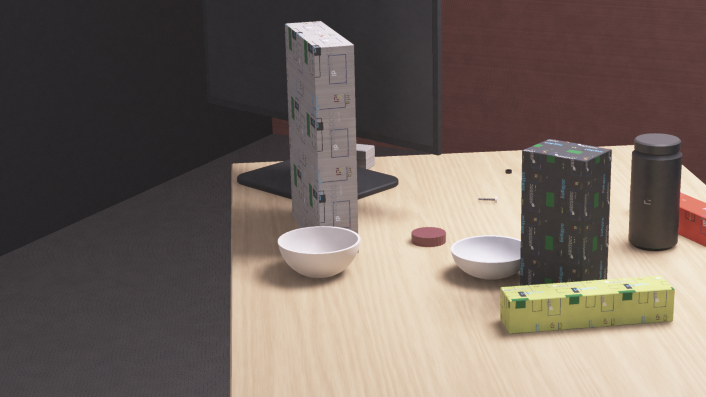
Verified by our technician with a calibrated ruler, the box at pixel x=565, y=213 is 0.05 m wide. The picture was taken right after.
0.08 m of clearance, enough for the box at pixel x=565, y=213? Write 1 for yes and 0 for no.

1

